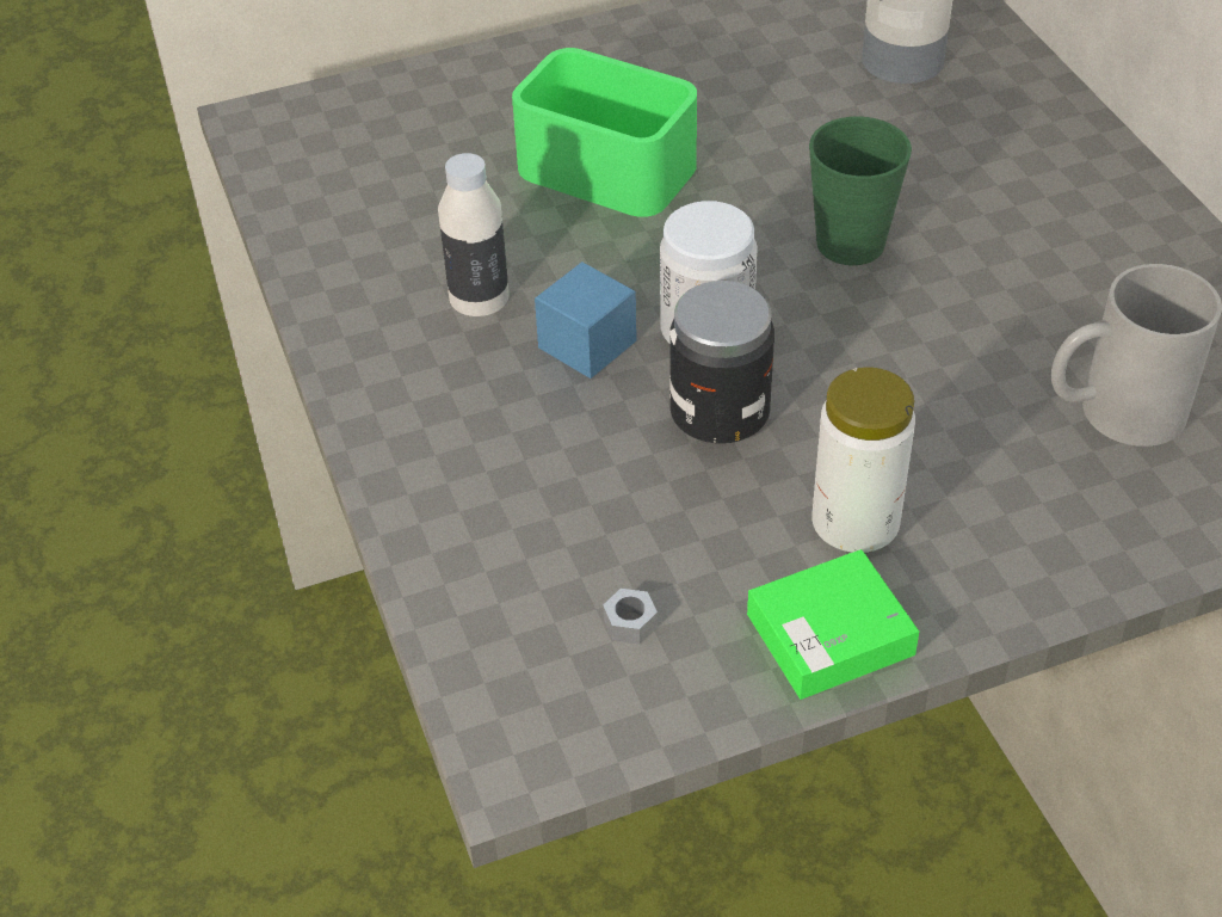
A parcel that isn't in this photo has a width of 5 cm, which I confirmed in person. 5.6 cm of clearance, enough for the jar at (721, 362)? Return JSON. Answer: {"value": false}
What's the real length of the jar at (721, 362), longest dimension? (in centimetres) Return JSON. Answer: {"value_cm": 11.8}
